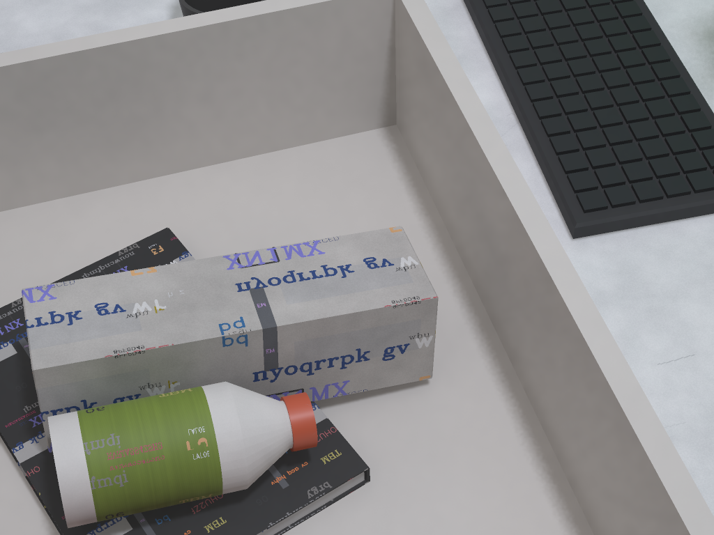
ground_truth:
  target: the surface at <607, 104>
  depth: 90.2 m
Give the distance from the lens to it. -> That 90.2 m doesn't fit this picture. I'd estimate 90.2cm.
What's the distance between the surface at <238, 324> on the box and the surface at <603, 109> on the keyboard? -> 34.4cm
